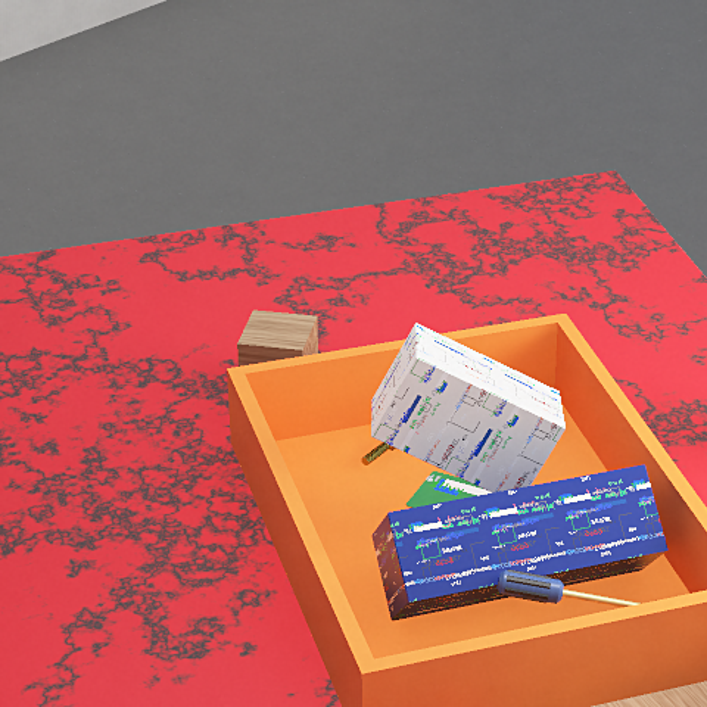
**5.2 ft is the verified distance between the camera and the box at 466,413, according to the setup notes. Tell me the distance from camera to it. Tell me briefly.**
The camera depth at the box at 466,413 is 5.2 ft.

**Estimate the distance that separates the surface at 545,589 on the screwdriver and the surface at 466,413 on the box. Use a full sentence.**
Going straight from the surface at 545,589 on the screwdriver to the surface at 466,413 on the box covers 0.5 ft.

